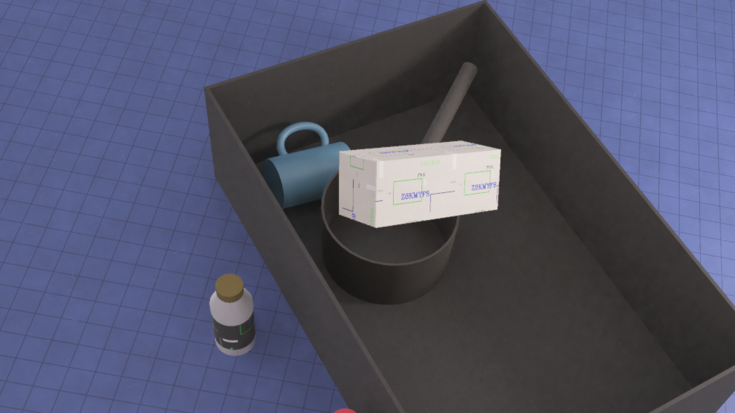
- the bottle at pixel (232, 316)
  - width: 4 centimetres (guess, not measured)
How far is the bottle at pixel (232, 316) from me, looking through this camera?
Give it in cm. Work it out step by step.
Actual size ≈ 4.6 cm
Edges: (211, 316), (253, 313)
Size in pixels = sqrt((253 - 211)^2 + (316 - 313)^2) = 42 px
Focal length ≈ 950 px
Distance = focal length * actual size / size in pixels = 950 * 4.6 / 42 = 104.0 cm
